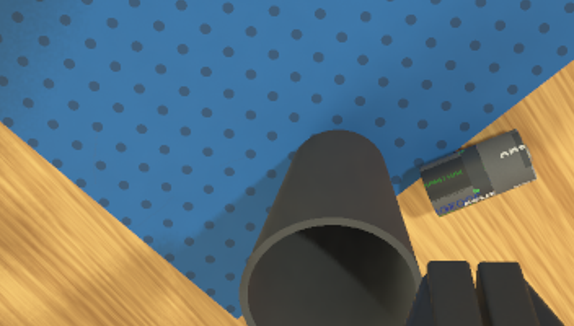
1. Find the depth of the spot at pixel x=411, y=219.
The distance between the lens and the spot at pixel x=411, y=219 is 0.364 meters.
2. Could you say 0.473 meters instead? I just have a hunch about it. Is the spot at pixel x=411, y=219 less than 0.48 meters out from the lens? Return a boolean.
true
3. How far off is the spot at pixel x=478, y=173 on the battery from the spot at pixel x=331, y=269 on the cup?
Straight-line distance, the spot at pixel x=331, y=269 on the cup to the spot at pixel x=478, y=173 on the battery: 0.079 meters.
